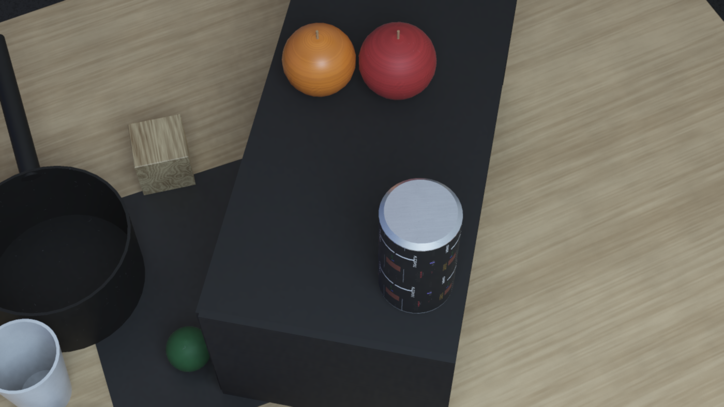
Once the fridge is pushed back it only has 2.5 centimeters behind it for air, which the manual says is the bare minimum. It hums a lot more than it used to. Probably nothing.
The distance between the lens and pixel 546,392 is 111 centimeters.
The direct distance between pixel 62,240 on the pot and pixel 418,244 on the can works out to 51 centimeters.
